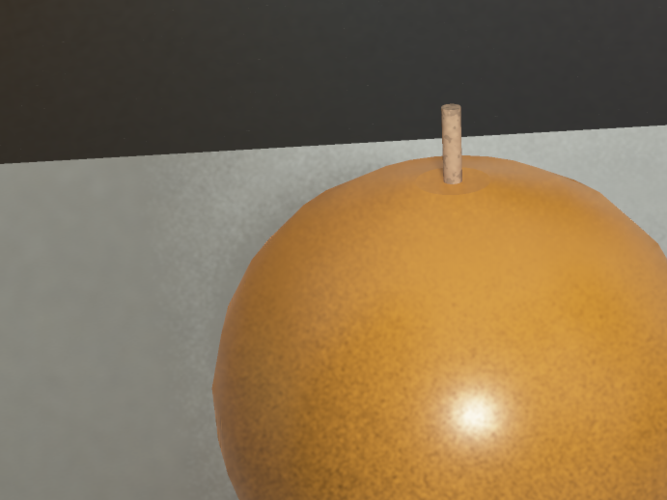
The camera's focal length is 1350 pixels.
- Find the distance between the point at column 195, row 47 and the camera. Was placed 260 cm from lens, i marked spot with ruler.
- 260 cm.
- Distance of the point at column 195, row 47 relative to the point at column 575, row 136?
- 233.1 cm.
